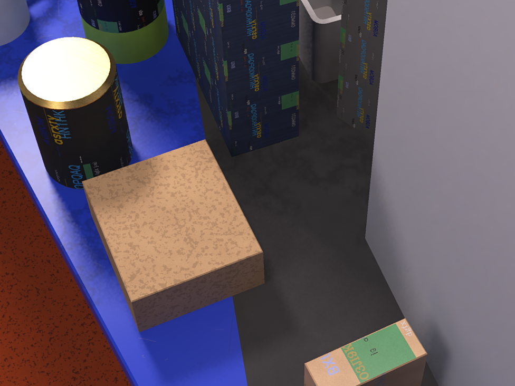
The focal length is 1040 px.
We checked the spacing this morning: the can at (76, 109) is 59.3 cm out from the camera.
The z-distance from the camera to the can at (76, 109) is 59.3 cm.
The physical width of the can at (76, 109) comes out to 5.5 cm.
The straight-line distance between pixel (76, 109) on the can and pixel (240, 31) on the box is 10.4 cm.
